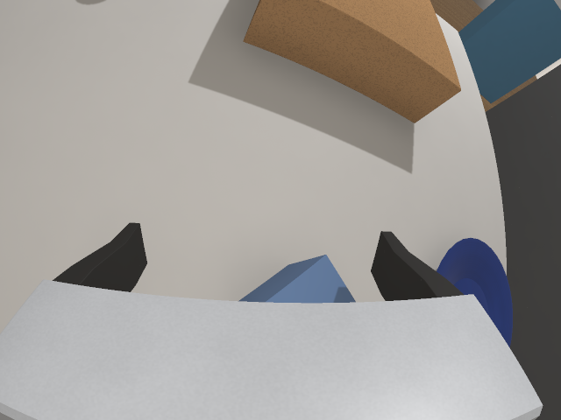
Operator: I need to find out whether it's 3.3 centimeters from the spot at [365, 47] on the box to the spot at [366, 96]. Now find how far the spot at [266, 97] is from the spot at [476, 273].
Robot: Approximately 24.7 centimeters
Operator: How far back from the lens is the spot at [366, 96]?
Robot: Approximately 25.9 centimeters
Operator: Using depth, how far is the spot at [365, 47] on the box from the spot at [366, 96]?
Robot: Approximately 5.7 centimeters
